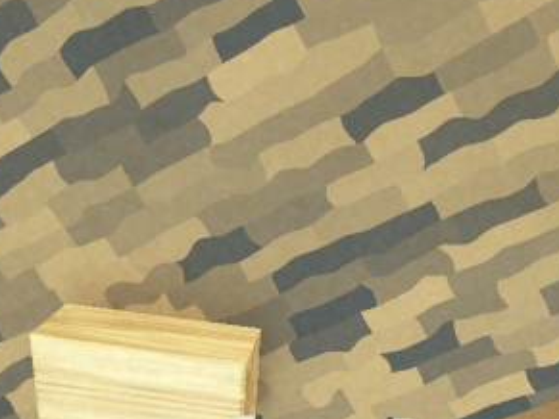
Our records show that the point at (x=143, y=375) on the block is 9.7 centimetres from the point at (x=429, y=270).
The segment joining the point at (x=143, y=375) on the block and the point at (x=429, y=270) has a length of 9.7 centimetres.
